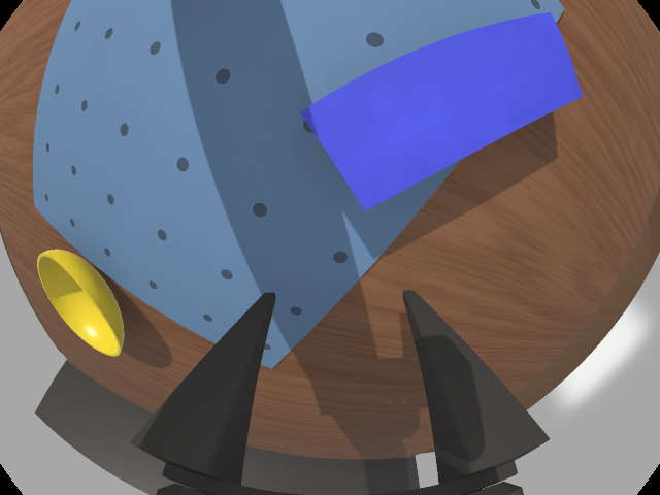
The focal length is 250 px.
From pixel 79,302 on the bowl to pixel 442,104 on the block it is 38 cm.
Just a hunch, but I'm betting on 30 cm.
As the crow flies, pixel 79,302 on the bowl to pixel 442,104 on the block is 38 cm.
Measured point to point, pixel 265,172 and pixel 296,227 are 3.7 cm apart.
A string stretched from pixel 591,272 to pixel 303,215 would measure 31.4 cm.
